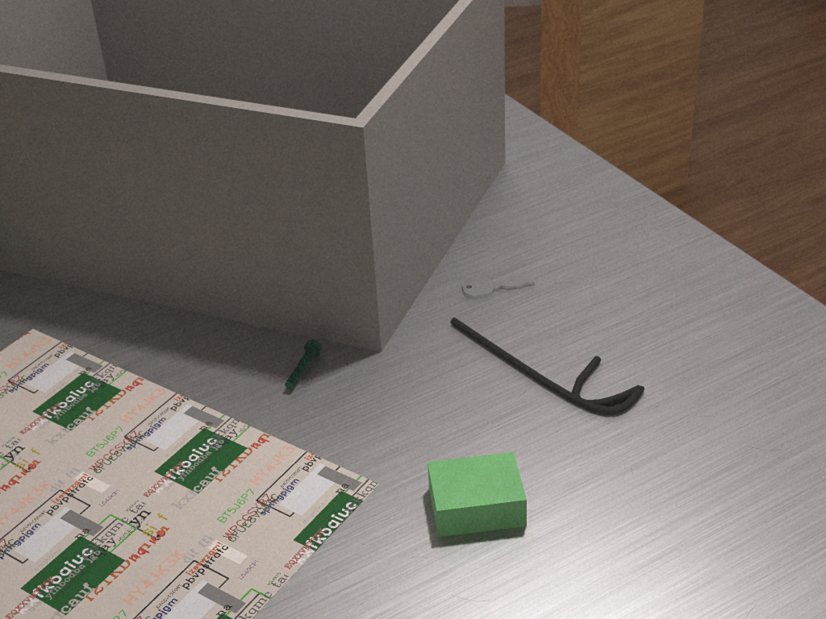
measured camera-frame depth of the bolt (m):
0.848
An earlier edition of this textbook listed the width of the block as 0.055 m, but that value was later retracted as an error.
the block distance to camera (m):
0.717
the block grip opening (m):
0.051
